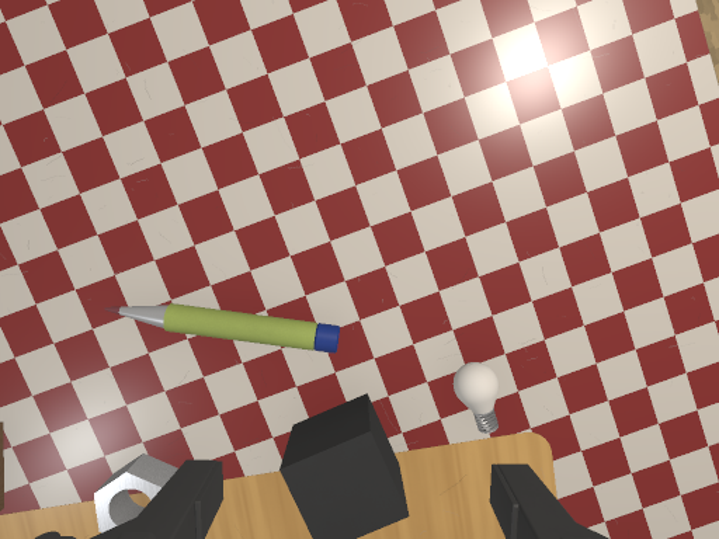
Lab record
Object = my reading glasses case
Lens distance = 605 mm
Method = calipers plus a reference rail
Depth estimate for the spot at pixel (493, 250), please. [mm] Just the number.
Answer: 253
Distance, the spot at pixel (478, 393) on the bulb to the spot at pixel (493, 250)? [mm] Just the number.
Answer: 80
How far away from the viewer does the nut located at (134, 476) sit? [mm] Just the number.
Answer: 242
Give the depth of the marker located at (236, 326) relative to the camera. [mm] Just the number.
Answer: 239
